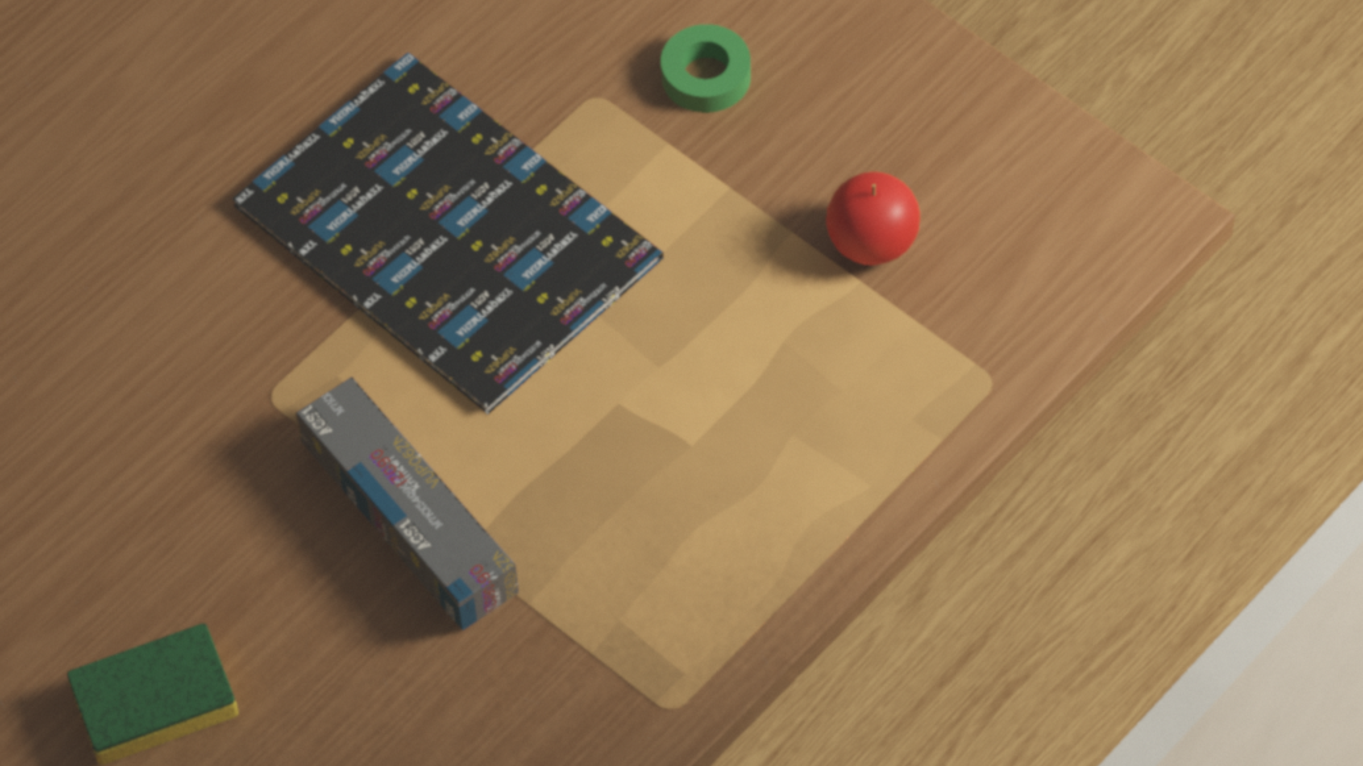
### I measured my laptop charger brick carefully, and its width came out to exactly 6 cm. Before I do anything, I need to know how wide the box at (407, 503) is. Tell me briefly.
About 5 cm.

